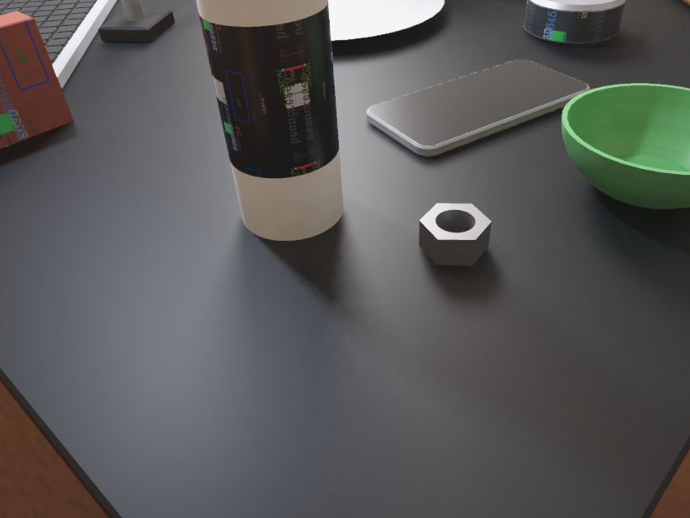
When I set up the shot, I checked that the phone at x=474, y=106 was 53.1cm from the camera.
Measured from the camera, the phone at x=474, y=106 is 53.1cm away.
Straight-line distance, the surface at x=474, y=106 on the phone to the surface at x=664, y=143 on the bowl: 15.9cm.
